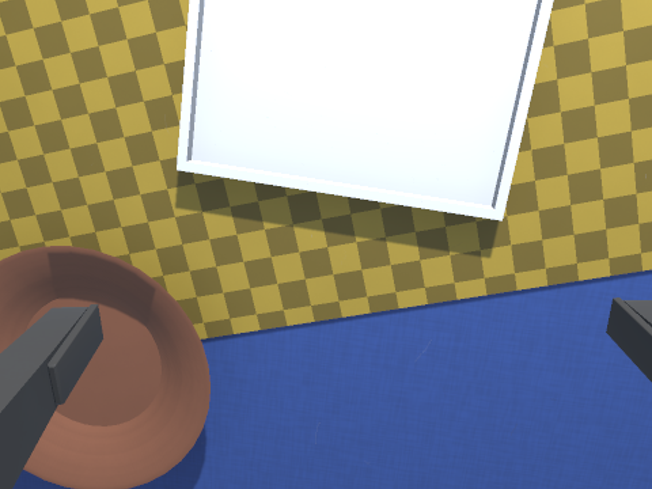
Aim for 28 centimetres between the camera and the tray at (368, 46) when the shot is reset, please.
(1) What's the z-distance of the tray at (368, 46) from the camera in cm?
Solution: 27.8
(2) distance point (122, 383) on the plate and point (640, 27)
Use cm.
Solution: 32.7
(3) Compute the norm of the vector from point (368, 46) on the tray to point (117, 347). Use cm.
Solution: 21.5
